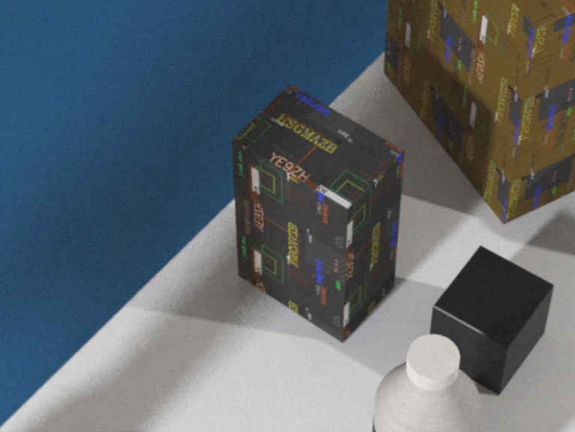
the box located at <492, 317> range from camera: 1.131 metres
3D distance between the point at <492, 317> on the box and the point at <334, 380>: 0.12 metres
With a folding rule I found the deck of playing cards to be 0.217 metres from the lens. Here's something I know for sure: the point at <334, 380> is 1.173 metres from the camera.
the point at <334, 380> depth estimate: 1.173 metres
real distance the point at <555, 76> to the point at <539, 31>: 0.058 metres
